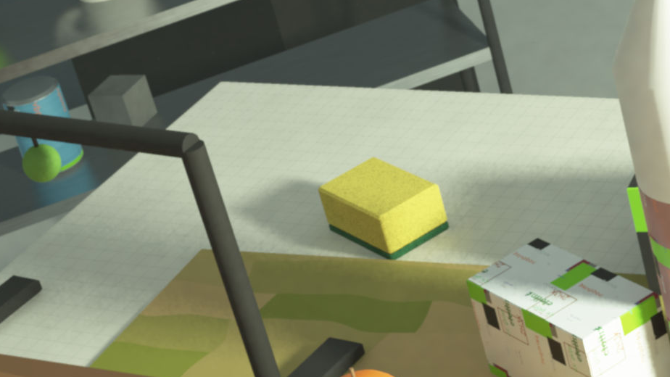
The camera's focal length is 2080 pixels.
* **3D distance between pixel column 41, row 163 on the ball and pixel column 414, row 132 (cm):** 43
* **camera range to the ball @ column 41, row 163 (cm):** 142
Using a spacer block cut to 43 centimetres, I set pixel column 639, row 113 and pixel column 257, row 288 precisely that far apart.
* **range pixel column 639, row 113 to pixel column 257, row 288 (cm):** 43
